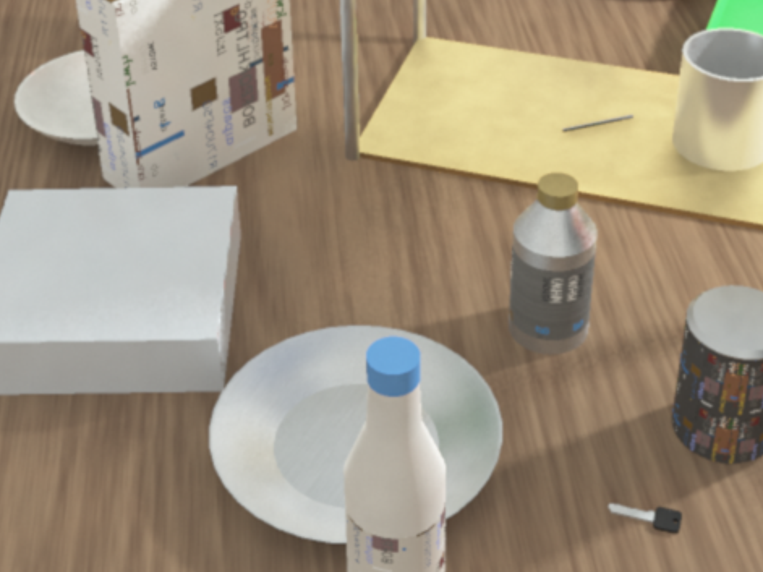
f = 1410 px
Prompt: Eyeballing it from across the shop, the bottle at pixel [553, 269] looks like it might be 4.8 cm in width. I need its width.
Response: Approximately 6 cm

